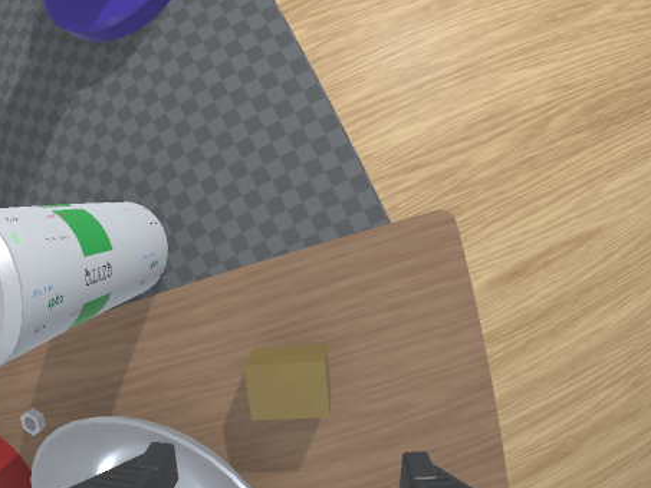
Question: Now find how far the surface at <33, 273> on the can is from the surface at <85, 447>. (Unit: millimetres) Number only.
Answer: 180

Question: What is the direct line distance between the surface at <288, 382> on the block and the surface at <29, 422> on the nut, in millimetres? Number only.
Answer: 201

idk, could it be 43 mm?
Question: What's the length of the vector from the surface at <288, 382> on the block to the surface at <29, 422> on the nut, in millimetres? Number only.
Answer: 201

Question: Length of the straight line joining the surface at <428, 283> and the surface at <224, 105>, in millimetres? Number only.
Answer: 146

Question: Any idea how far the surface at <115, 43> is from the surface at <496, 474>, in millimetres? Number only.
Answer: 355

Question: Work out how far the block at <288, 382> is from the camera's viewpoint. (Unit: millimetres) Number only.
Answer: 218

